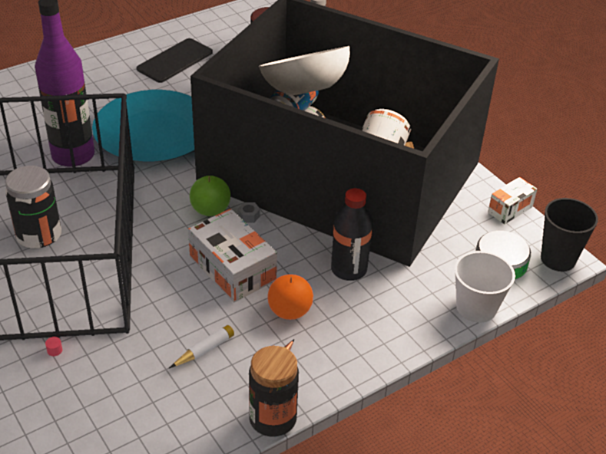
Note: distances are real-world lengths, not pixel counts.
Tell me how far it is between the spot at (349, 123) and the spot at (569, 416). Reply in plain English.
In the real scene, the spot at (349, 123) and the spot at (569, 416) are separated by 42.7 inches, point to point.
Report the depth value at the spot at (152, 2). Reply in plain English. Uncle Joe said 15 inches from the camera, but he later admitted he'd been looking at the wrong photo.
The spot at (152, 2) sits 150.8 inches from the camera.
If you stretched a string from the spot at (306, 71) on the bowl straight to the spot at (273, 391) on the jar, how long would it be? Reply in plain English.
The 3D distance between the spot at (306, 71) on the bowl and the spot at (273, 391) on the jar comes to 22.2 inches.
